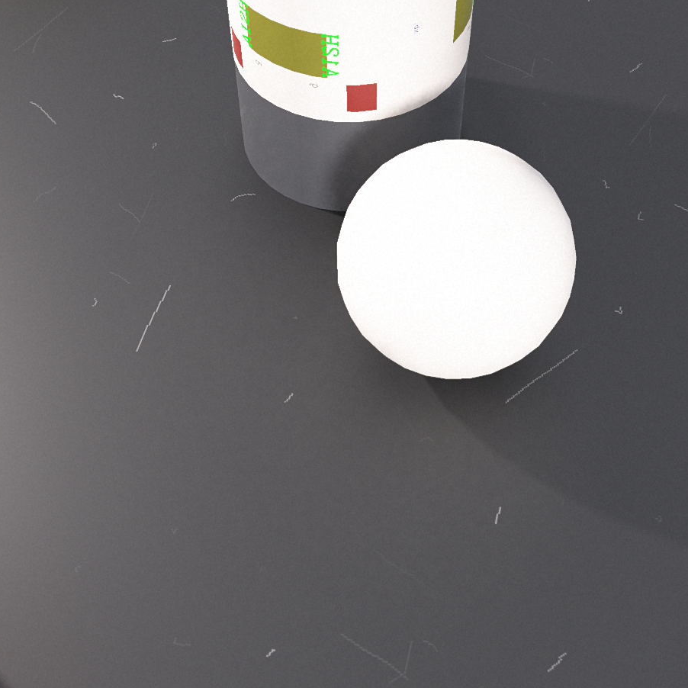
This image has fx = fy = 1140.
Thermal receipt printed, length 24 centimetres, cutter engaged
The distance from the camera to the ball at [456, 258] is 28.9 centimetres.
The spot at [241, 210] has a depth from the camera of 38 centimetres.
